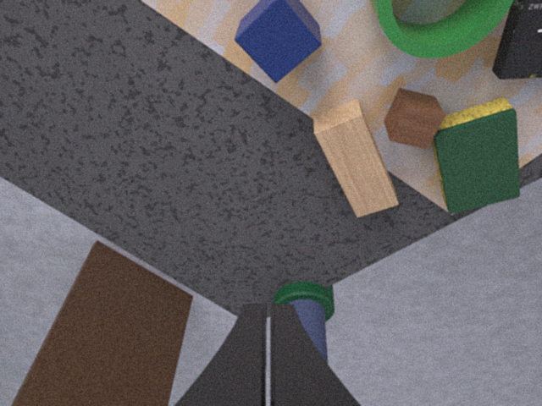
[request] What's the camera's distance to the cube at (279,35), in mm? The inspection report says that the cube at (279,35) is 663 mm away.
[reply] 663 mm
